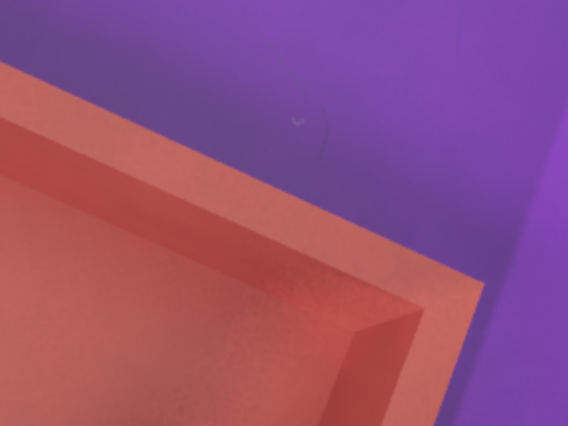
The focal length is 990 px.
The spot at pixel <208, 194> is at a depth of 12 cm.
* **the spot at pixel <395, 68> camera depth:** 17 cm
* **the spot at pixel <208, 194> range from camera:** 12 cm
